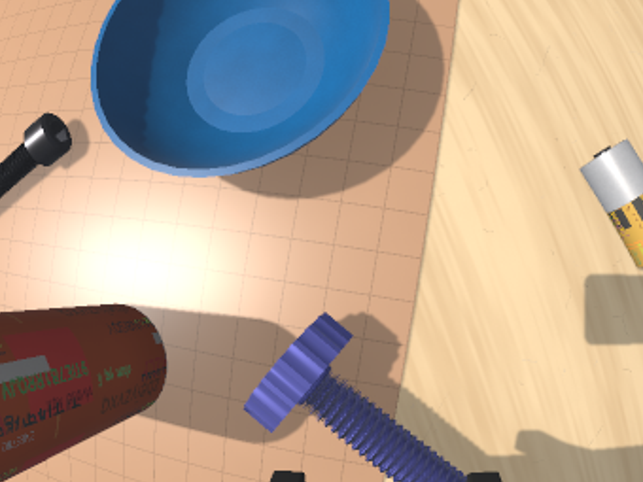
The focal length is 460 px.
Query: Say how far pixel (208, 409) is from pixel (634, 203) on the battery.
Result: around 8 inches
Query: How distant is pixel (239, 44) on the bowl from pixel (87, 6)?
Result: around 4.6 inches
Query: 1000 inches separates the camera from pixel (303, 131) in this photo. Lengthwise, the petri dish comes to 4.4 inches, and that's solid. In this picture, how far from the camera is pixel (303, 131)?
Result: That 1000 inches doesn't fit this picture. I'd estimate 7.1 inches.
